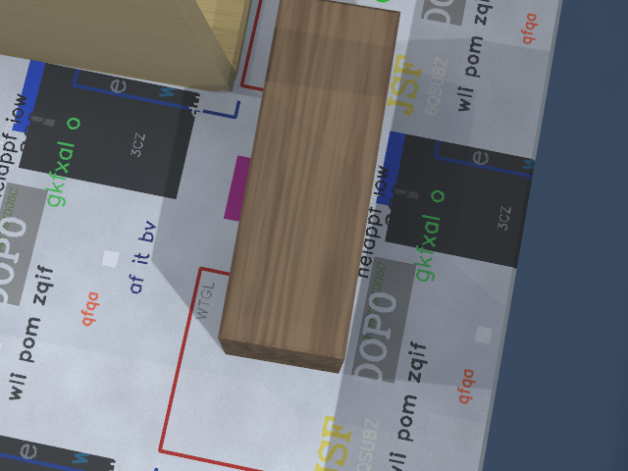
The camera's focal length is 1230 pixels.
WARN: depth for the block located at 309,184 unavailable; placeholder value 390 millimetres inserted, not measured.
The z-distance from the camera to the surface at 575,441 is 1185 millimetres.
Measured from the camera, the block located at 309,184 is 453 millimetres away.
